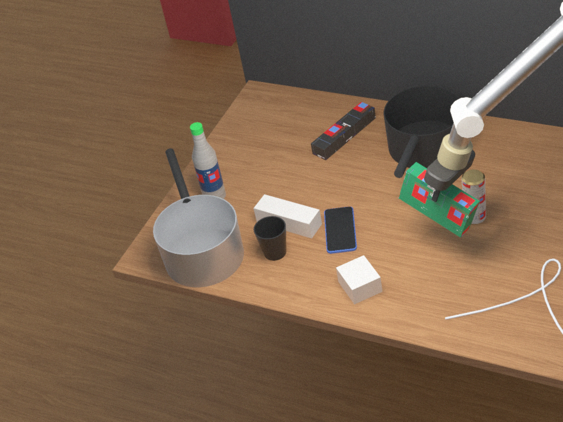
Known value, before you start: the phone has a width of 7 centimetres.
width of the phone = 7 centimetres
